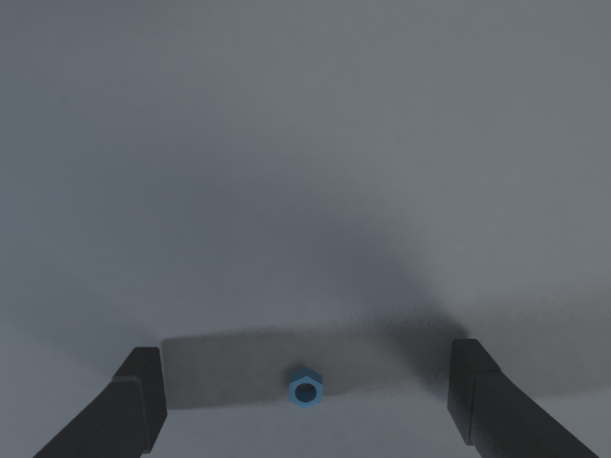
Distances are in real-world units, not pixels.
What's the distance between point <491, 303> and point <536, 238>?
approx. 22mm
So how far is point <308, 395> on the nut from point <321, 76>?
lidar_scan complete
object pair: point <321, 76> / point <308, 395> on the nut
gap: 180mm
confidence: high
180mm
